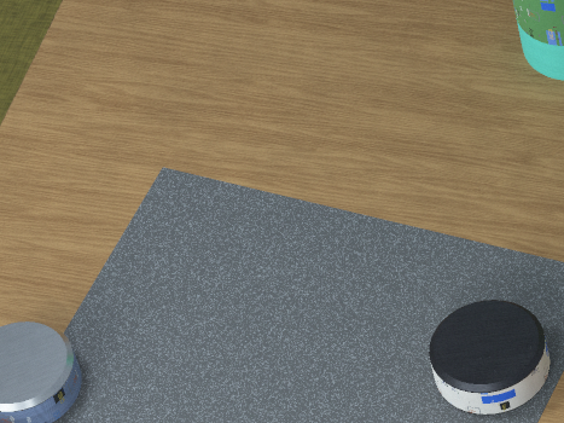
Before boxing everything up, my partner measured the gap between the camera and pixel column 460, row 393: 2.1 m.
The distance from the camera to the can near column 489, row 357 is 2.1 m.
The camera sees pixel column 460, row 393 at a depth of 2.1 m.
